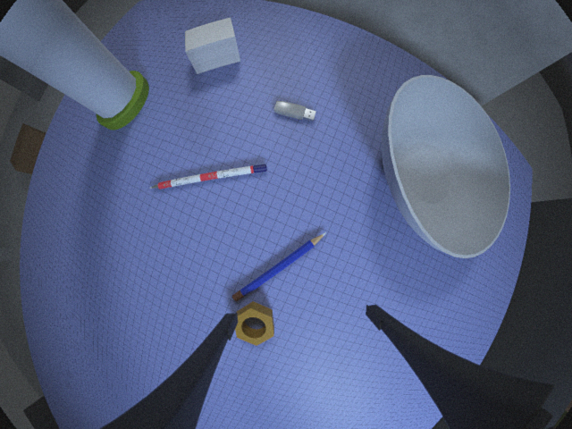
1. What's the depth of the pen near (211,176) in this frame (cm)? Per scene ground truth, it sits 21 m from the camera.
About 20.8 centimeters, going by the photo. Is 21 m a typo?
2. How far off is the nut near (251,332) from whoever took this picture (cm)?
Approx. 20 centimeters
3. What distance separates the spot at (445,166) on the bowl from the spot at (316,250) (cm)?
Approx. 20.4 centimeters
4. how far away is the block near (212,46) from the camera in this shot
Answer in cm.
Approx. 18 centimeters
